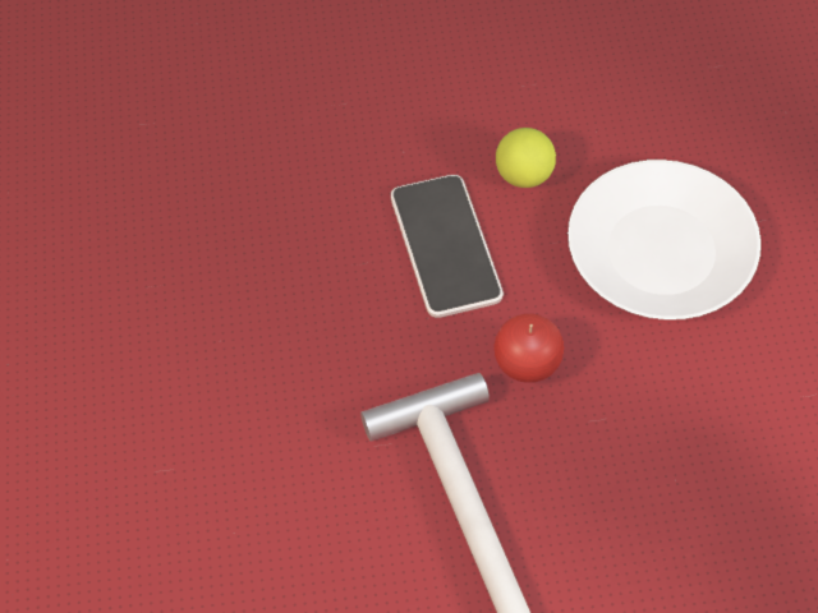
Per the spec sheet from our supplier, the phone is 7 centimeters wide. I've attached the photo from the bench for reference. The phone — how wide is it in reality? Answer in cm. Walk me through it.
True size = 7.0 cm (as stated)
There's nothing to calculate: the width is 7.0 cm.
